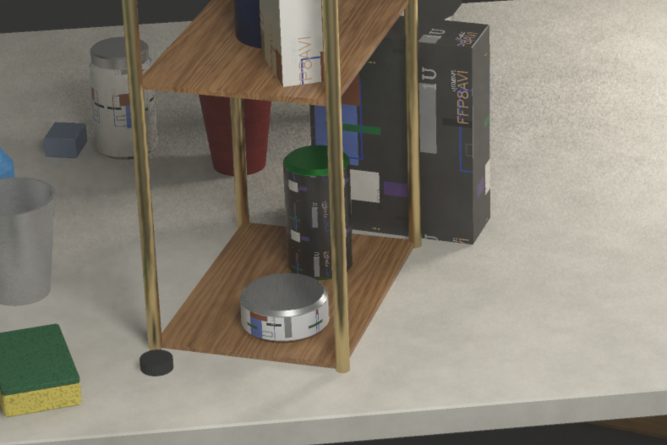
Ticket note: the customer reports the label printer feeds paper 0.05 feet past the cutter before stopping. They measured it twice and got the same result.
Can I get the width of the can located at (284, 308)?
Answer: 0.3 feet
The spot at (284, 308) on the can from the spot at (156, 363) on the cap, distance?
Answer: 0.4 feet
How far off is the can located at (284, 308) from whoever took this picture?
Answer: 7.5 feet
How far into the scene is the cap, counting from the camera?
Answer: 7.4 feet
